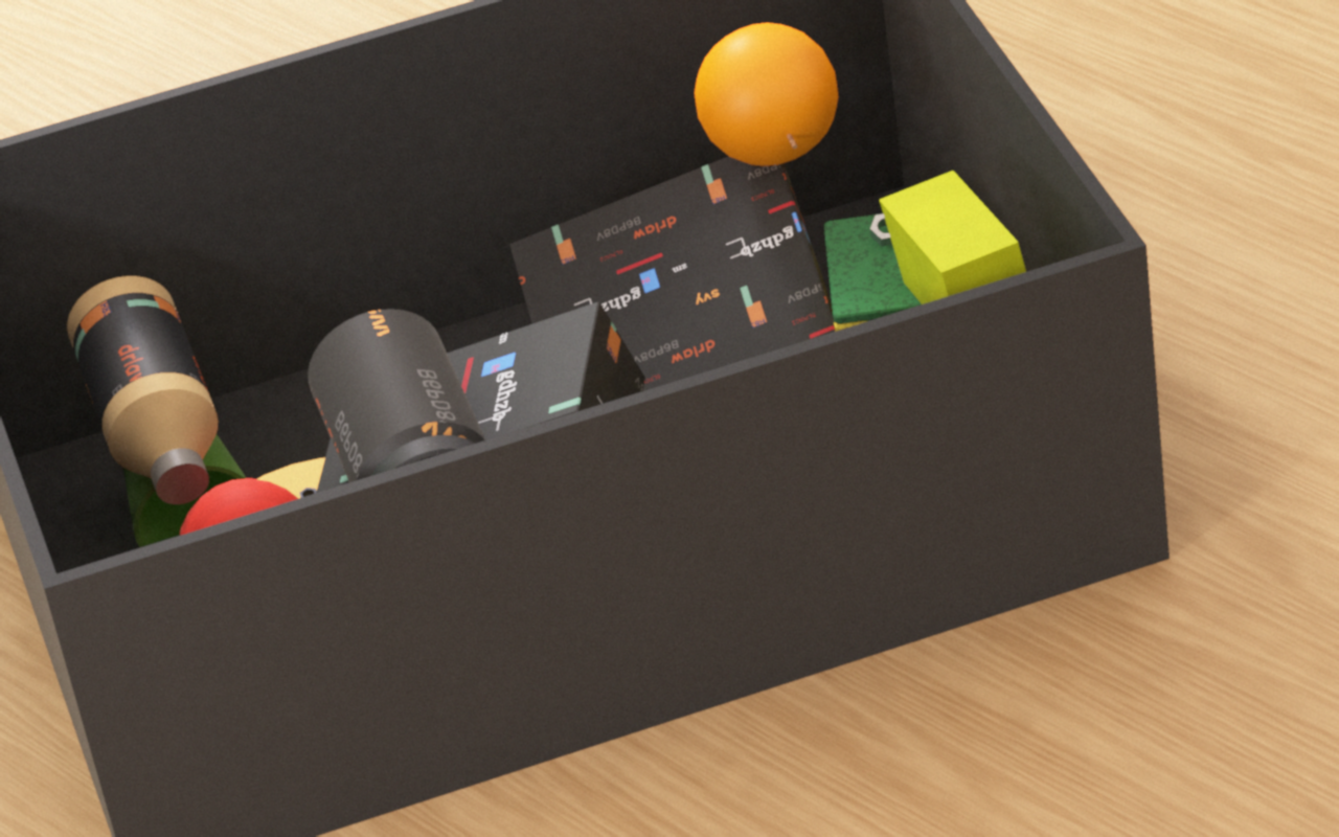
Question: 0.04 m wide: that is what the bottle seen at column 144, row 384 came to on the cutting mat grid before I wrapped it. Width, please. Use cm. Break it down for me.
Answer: True size: about 4.0 cm (from the question)
There's nothing to calculate: the width is 4.0 cm.
